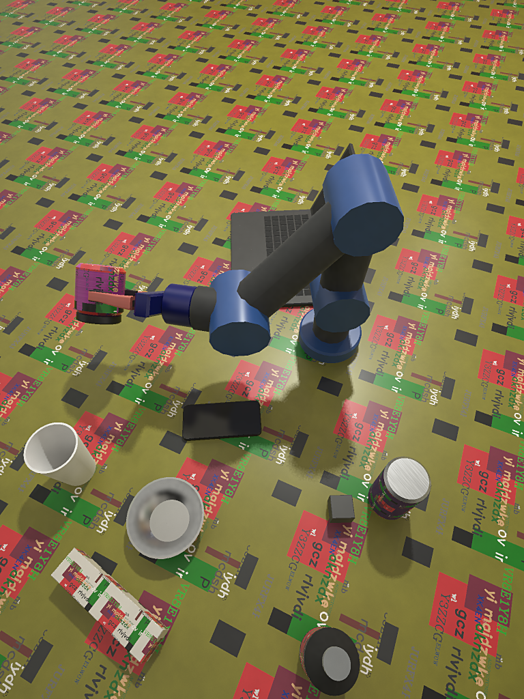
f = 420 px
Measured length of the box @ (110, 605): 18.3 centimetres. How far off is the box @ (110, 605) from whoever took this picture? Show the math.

Real span ~ 18.3 cm, as given
Edges: (62, 561), (156, 647)
Span in pixels = sqrt((156 - 62)**2 + (647 - 561)**2) = 127 px
Distance = focal length * real span / span in pixels = 420 * 18.3 / 127 = 60.5 cm
